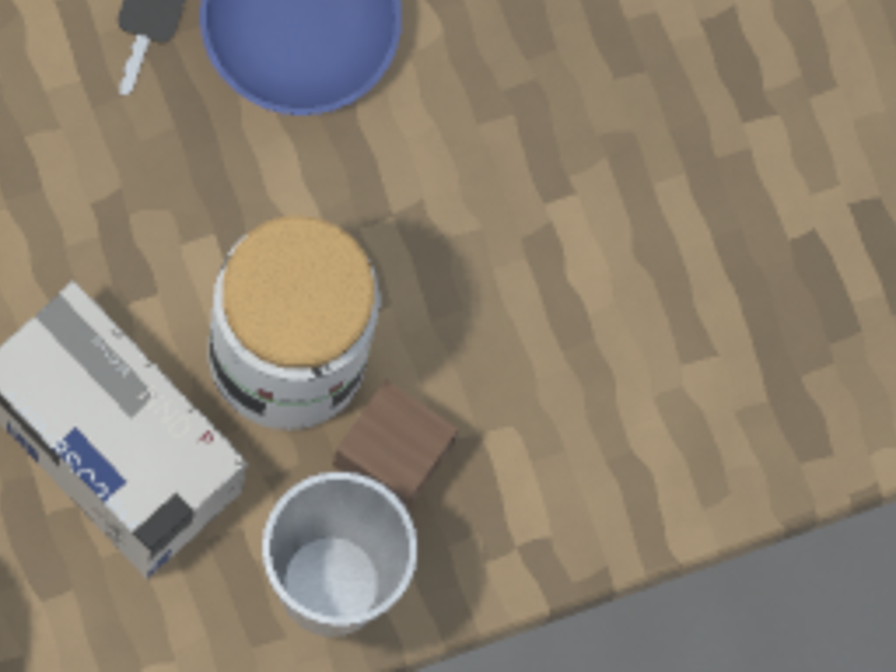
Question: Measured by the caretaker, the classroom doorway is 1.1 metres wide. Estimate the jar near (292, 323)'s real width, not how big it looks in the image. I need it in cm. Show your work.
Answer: Distance from the camera ≈ 319.6 cm
Opposite edges: (215, 313), (371, 333)
Span in the image = √((371 − 215)² + (333 − 313)²) = 157 px
Focal length ≈ 7340 px
Actual span = distance from the camera × span in the image / focal length = 319.6 × 157 / 7340 = 6.8 cm
